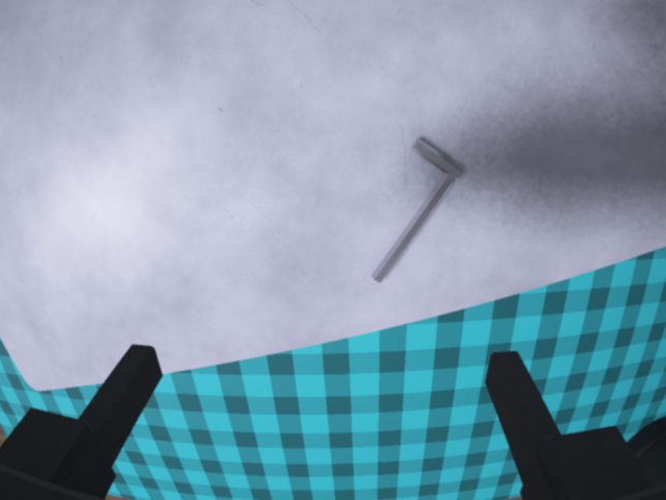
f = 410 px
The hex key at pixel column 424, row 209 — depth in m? I'd say 0.214 metres.
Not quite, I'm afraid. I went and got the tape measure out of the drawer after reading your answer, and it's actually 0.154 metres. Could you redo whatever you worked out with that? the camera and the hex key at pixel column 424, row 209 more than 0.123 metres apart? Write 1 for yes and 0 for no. 1
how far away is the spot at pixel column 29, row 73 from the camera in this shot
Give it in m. 0.139 metres from the camera.
